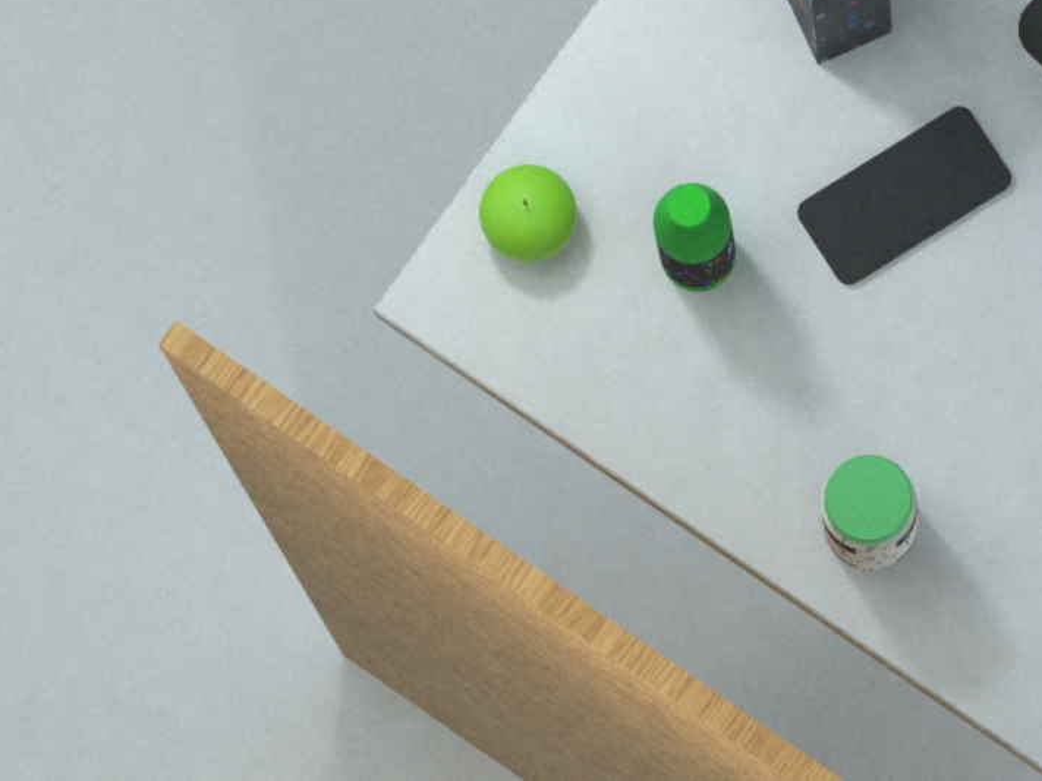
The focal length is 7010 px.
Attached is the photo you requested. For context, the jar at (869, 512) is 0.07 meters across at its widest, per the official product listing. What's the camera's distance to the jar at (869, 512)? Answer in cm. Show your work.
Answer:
Physical size ≈ 7.0 cm (as stated)
Edge pixels: (821, 512), (916, 512)
Size in pixels = 916 - 821 = 95 px
Depth = focal length × physical size / size in pixels = 7010 × 7.0 / 95 = 516.5 cm
